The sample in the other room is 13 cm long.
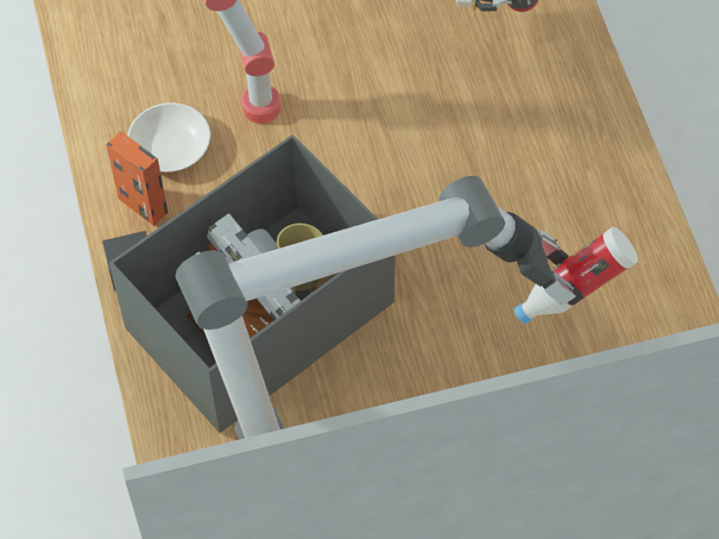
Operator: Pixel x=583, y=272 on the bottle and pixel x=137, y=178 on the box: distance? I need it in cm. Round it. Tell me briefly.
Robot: Around 81 cm, point to point.
